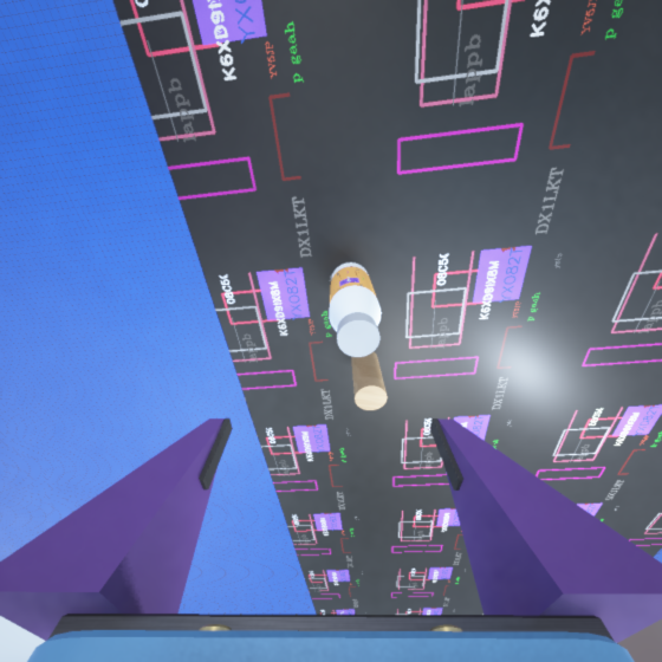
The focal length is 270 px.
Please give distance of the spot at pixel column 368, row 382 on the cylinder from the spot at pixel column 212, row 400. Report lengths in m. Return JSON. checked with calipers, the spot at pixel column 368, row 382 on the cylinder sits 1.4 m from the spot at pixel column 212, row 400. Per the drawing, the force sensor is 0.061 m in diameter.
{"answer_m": 1.4}
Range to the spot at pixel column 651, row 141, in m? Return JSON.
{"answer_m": 0.22}
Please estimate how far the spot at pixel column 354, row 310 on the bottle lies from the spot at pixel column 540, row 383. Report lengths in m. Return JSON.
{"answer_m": 0.3}
